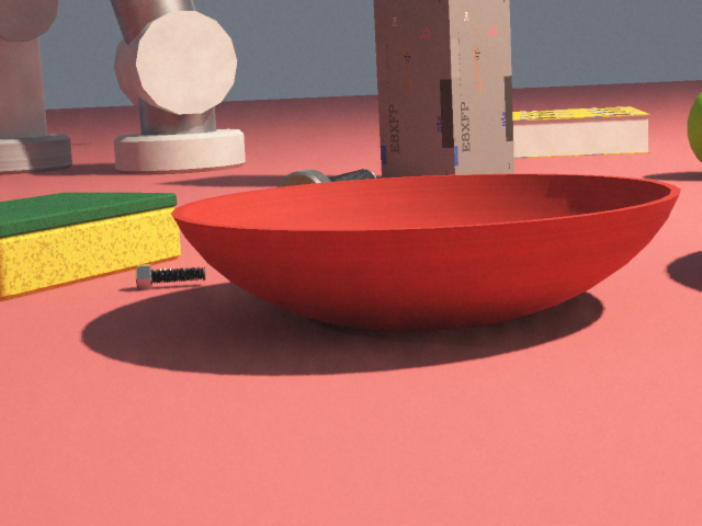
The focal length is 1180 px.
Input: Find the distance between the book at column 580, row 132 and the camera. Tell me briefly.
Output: Roughly 105 centimetres from the viewpoint.
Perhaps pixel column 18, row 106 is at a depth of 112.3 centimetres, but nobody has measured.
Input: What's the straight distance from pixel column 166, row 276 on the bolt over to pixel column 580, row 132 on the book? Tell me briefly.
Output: Around 66 centimetres, point to point.
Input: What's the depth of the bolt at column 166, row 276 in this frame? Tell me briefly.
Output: Approximately 46.3 centimetres.
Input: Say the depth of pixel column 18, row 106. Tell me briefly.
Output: 120.3 centimetres.
